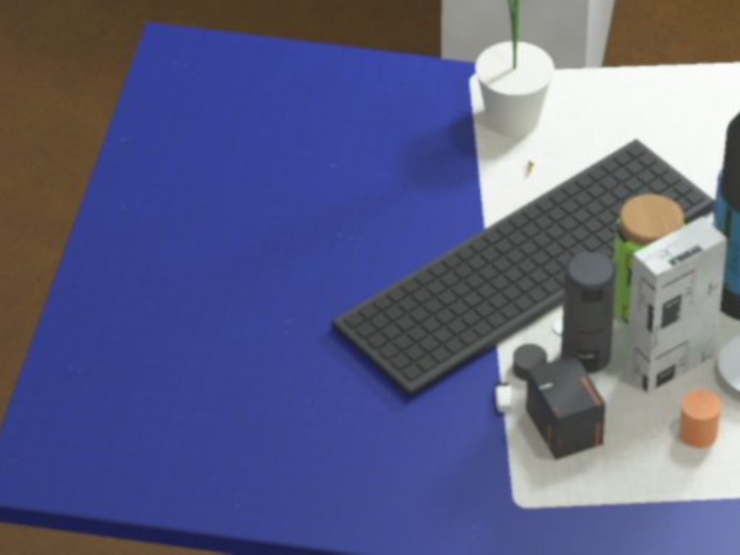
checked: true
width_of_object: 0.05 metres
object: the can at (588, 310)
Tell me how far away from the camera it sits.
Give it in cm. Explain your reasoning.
True size = 5.0 cm (given)
Opposite edges: (563, 311), (613, 314)
Apparent size = √((613 - 563)² + (314 - 311)²) = 50 px
Focal length ≈ 3120 px
Distance from the camera = focal length · true size / apparent size = 3120 · 5.0 / 50 = 312.0 cm
